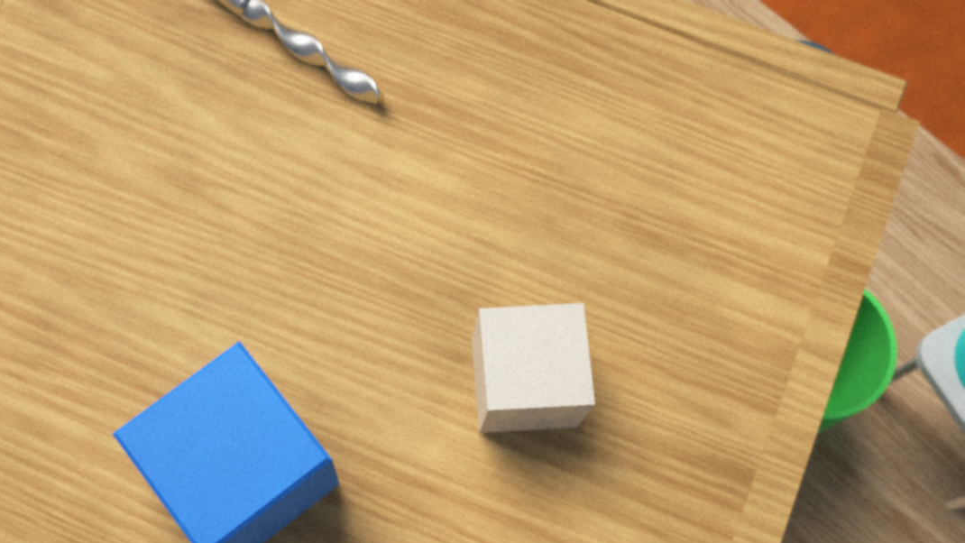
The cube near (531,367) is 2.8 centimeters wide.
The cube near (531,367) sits 24.5 centimeters from the camera.
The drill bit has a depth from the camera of 29.2 centimeters.
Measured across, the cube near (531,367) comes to 2.8 centimeters.
